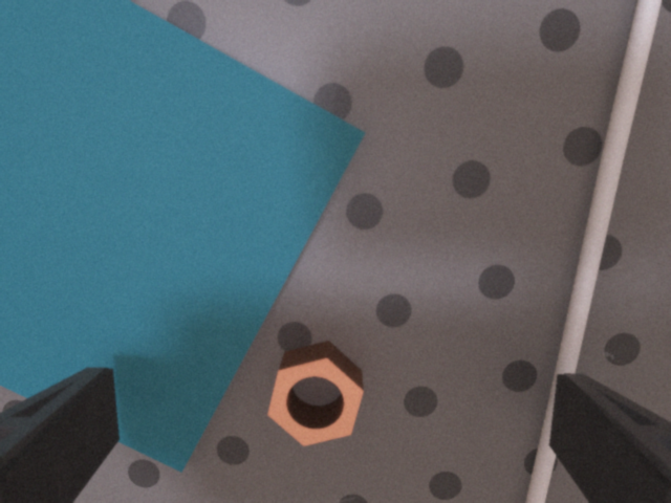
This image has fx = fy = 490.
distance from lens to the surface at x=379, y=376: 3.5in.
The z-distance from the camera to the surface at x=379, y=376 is 3.5in.
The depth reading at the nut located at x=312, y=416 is 3.4in.
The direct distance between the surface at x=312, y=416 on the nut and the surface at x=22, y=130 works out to 2.6in.
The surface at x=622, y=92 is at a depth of 3in.
